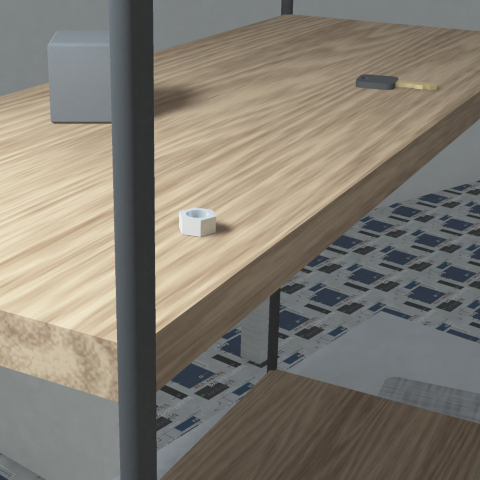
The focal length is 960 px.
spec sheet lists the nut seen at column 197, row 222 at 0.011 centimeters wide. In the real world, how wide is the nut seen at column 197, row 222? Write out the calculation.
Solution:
0.011 centimeters can't be right, so I'll go by the picture.
Distance from the camera: about 26.7 cm
Opposite edges: (179, 222), (215, 222)
Apparent span = 215 - 179 = 36 px
Actual span = distance from the camera * apparent span / focal length = 26.7 * 36 / 960 = 1.0 cm
